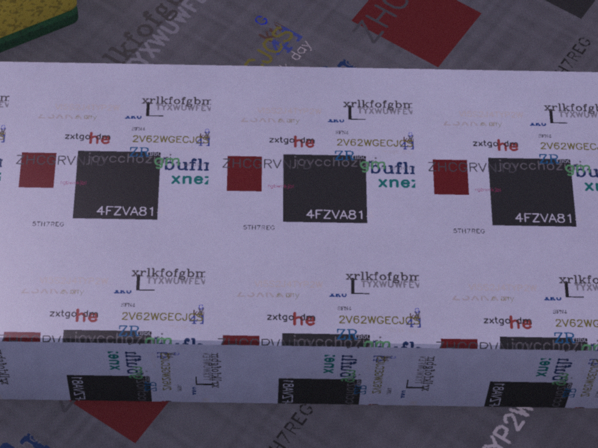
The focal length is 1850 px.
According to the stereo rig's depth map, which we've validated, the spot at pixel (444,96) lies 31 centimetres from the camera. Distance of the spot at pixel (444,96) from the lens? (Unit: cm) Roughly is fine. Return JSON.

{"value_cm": 31}

